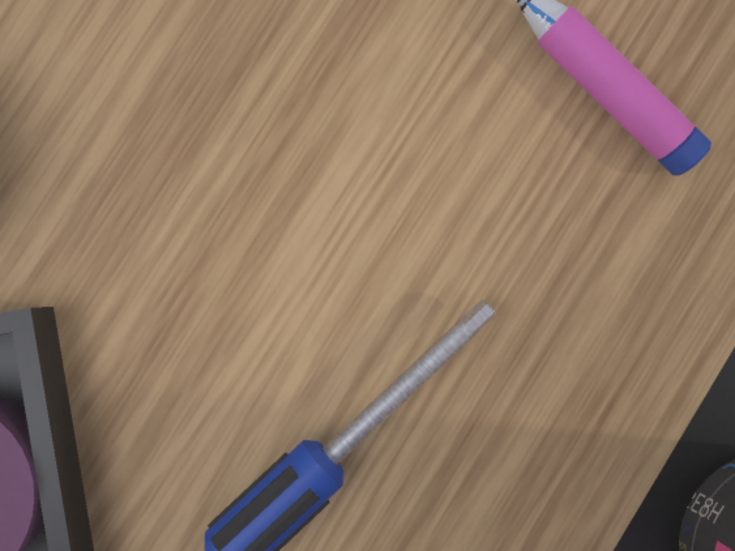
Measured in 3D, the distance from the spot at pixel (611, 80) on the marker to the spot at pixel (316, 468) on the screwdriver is 0.16 m.
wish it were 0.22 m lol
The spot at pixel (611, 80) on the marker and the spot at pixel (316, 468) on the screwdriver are 0.16 m apart.
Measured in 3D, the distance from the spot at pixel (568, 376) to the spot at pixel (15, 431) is 0.18 m.
